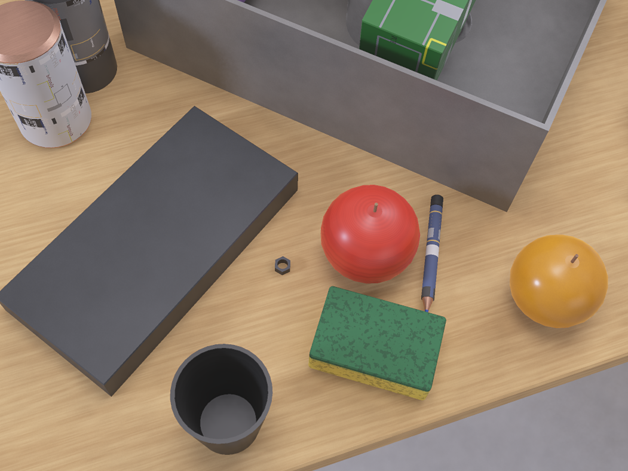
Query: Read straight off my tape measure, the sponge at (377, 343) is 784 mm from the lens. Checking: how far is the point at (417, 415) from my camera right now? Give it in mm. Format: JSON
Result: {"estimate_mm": 789}
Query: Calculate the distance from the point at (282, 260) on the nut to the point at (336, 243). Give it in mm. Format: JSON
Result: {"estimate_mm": 92}
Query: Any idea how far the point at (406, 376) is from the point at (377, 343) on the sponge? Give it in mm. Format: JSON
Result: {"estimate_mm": 44}
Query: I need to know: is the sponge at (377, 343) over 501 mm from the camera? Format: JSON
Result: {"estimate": true}
